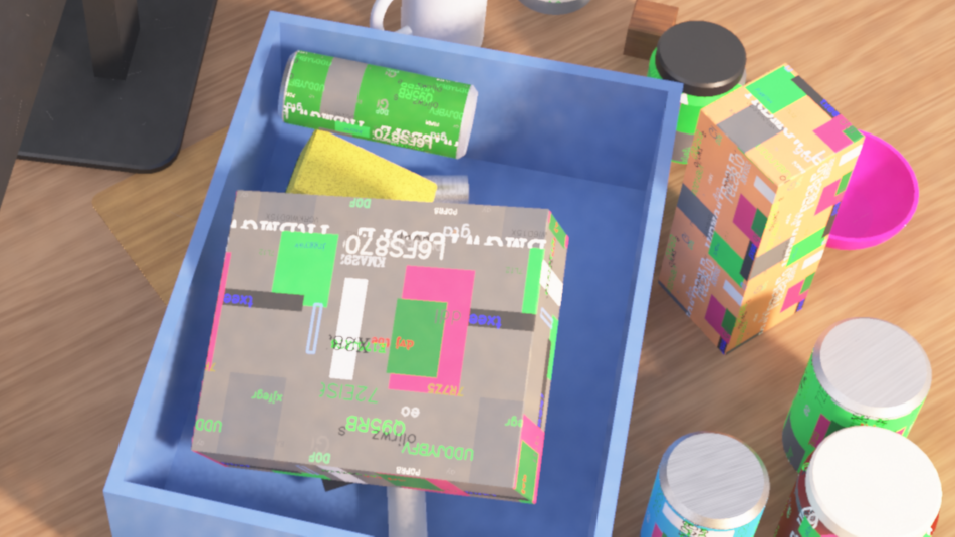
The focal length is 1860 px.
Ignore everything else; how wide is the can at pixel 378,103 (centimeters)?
5.2 centimeters

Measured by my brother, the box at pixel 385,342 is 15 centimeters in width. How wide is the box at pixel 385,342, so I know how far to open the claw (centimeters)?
15 centimeters

